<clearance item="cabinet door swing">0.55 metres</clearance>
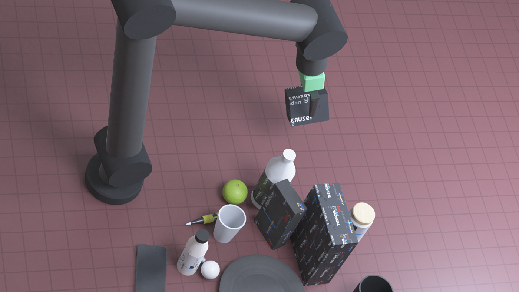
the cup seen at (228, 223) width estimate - 0.1 metres
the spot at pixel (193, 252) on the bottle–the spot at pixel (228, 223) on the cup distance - 0.2 metres
